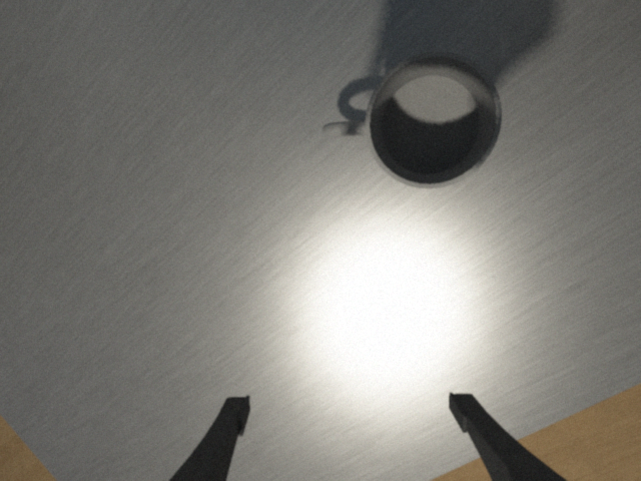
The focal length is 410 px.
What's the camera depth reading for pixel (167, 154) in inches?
15.6 inches
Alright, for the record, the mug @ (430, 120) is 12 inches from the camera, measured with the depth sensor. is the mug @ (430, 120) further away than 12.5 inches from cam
no
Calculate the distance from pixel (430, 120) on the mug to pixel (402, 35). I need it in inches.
2.6 inches
